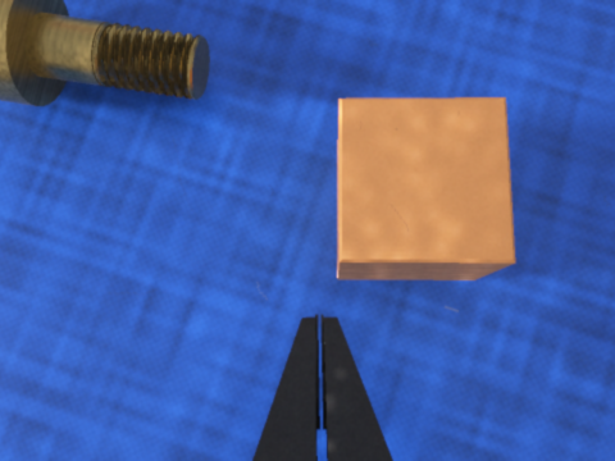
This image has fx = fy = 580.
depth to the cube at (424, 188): 14.4 centimetres
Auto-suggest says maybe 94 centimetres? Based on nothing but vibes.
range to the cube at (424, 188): 14.4 centimetres
